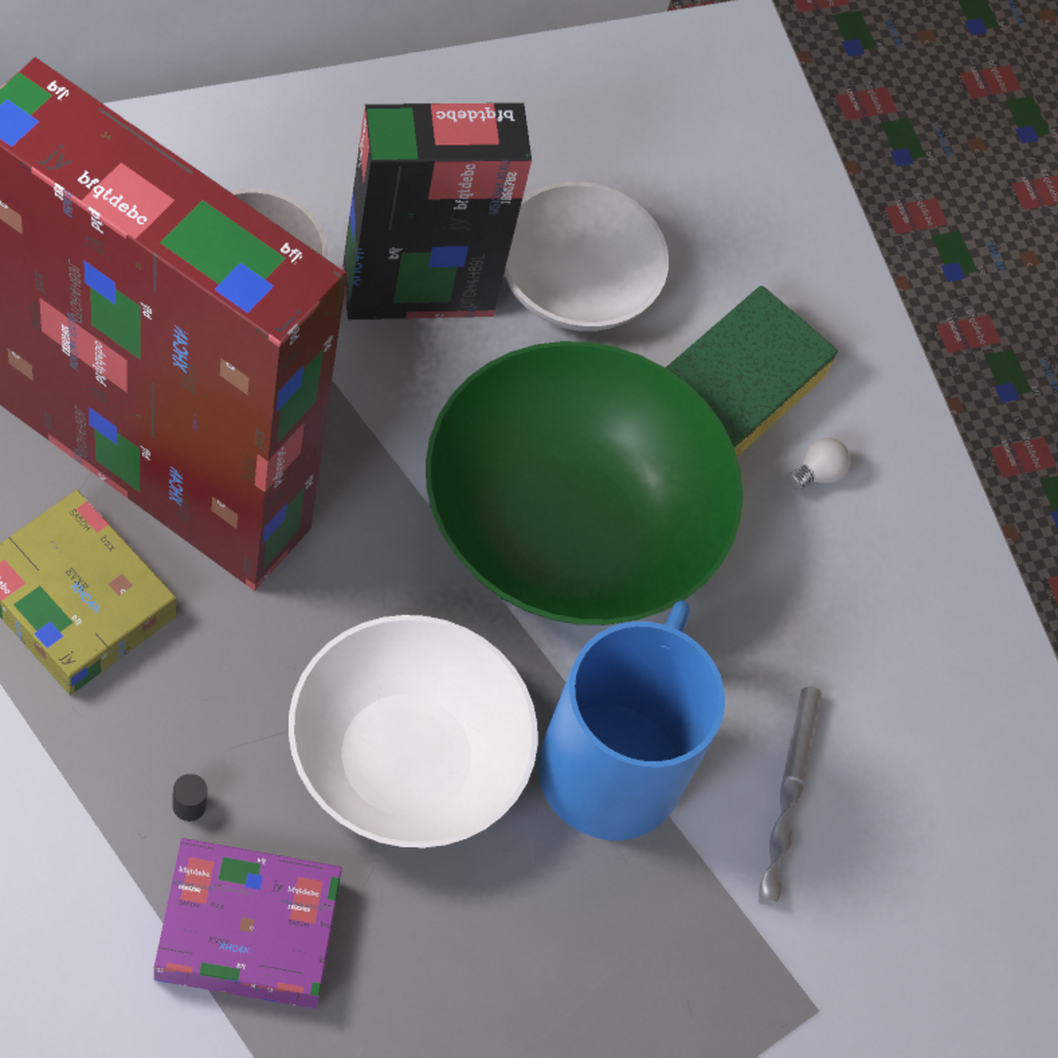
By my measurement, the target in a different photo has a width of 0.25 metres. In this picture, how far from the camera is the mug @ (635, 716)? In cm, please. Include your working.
Real span ≈ 8.2 cm
Opposite edges: (566, 683), (704, 752)
Span in the image = √((704 − 566)² + (752 − 683)²) = 154 px
Focal length ≈ 2410 px
Distance from the camera = focal length × real span ÷ span in the image = 2410 × 8.2 ÷ 154 = 128.3 cm
